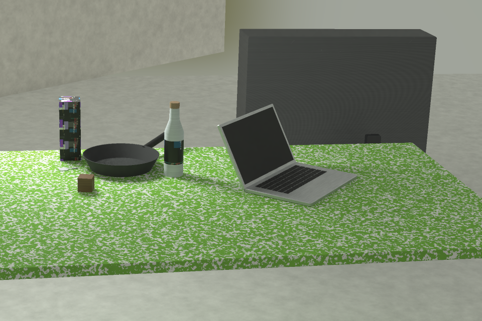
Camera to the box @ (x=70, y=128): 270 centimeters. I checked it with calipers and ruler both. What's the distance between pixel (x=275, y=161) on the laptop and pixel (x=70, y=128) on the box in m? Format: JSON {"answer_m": 0.55}
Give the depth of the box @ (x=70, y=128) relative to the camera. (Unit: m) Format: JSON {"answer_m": 2.7}
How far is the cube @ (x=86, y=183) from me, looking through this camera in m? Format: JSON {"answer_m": 2.48}
